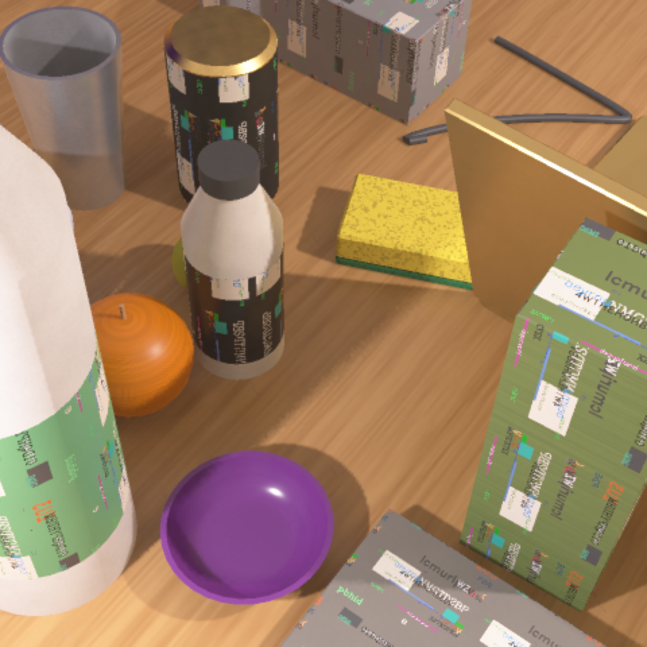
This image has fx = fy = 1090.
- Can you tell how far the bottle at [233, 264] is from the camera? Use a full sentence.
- The range from the camera to the bottle at [233, 264] is 55.6 centimeters.
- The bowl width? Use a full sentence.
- Width-wise, the bowl comes in at 8.6 centimeters.
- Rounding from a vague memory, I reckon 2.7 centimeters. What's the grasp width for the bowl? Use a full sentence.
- For the bowl, the width is 8.6 centimeters.
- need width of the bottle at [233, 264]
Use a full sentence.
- In reality, the bottle at [233, 264] is 5 centimeters wide.
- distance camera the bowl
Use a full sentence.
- The range from the camera to the bowl is 56.9 centimeters.
